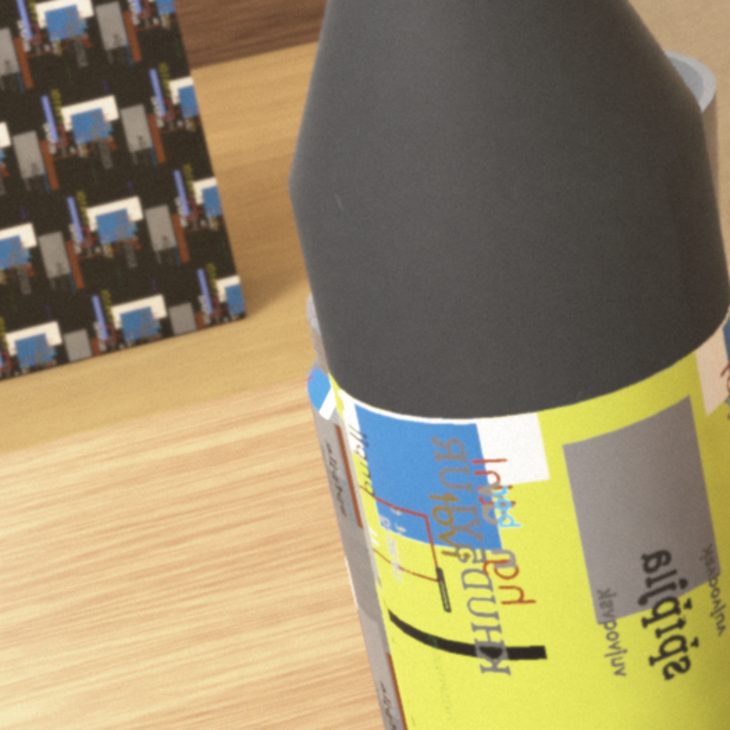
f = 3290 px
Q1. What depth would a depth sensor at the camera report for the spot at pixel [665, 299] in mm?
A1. 575 mm from the camera.

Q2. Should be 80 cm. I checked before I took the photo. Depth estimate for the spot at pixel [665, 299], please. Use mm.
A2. You said it's 800 mm.

